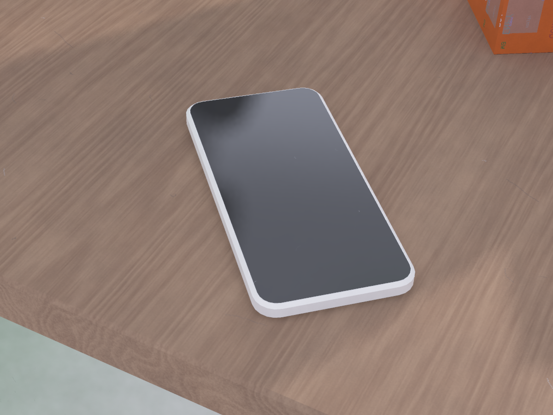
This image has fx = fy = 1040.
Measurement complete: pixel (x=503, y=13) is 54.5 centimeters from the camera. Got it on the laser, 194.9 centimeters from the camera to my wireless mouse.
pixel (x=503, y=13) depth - 54.5 centimeters
